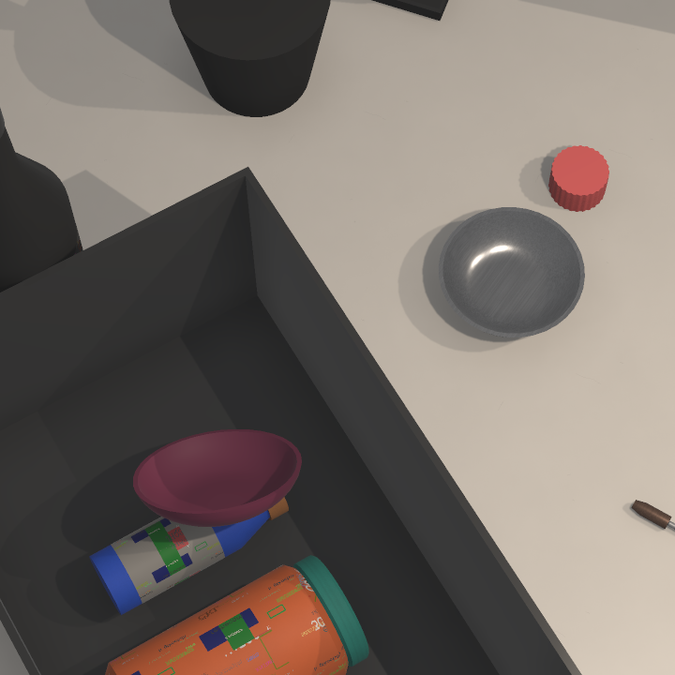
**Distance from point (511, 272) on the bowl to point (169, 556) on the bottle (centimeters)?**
Somewhere around 32 cm.

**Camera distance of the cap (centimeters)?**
Around 136 cm.

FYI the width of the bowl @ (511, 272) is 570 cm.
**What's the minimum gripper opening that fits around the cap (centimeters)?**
My estimate is 4 cm.

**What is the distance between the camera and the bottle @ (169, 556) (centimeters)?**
It's roughly 122 cm from the lens.

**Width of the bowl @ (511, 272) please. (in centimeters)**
About 10 cm, going by the photo. Is 570 cm a typo?

